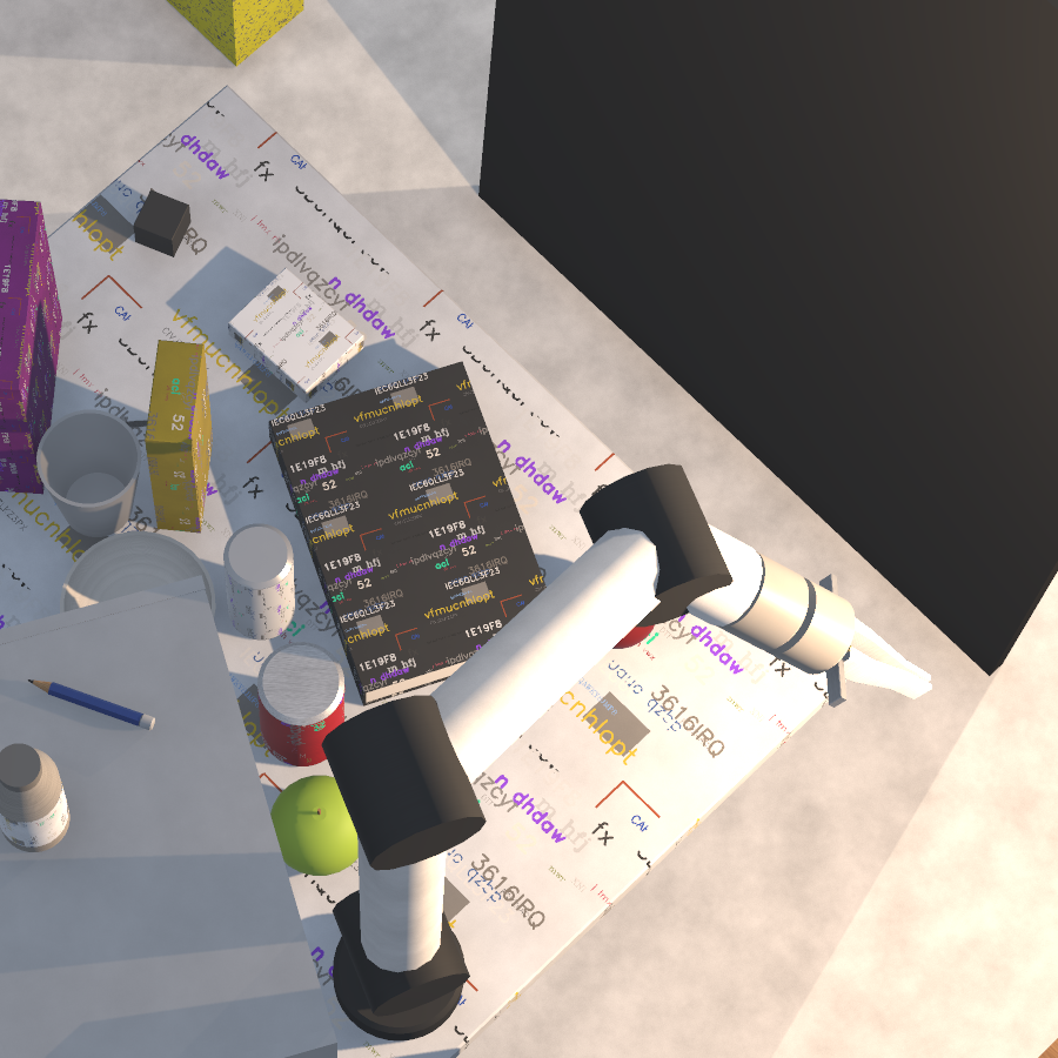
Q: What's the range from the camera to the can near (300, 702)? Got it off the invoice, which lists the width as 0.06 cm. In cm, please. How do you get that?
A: 0.06 cm can't be right, so I'll go by the picture.
True size: about 6.4 cm
Edge pixels: (259, 704), (343, 704)
Size in pixels = 343 - 259 = 84 px
Focal length: about 3500 px
Depth = focal length * true size / size in pixels = 3500 * 6.4 / 84 = 266.7 cm
